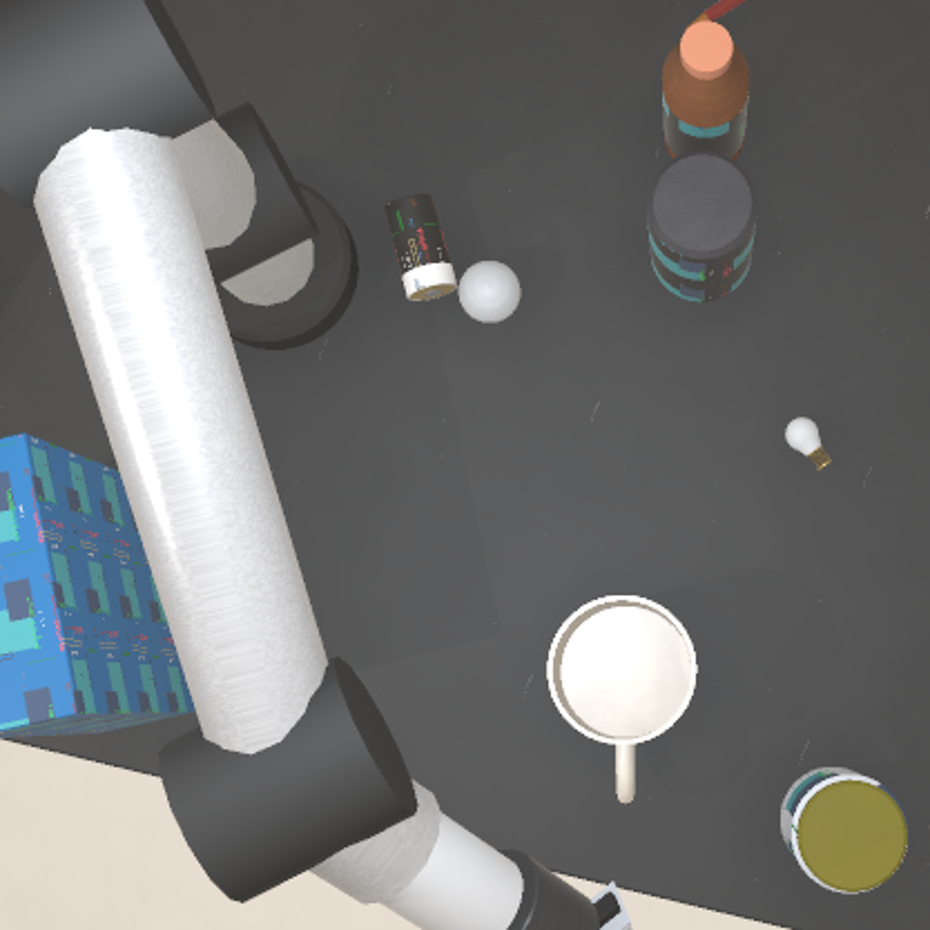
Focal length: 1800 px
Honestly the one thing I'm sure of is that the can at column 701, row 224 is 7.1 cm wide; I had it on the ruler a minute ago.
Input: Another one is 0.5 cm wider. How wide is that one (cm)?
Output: 7.6 cm
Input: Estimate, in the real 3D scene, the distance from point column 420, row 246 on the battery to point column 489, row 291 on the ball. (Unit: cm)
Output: 6.3 cm
